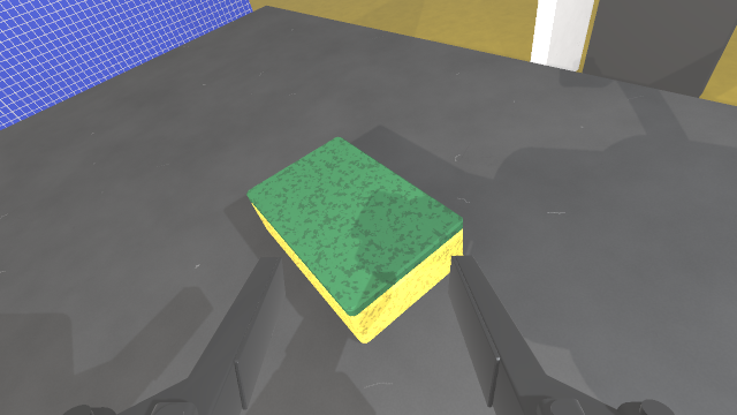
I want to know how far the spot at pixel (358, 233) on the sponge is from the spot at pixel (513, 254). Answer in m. 0.078 m
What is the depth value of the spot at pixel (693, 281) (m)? 0.157 m
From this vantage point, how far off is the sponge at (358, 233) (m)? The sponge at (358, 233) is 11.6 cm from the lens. 0.116 m
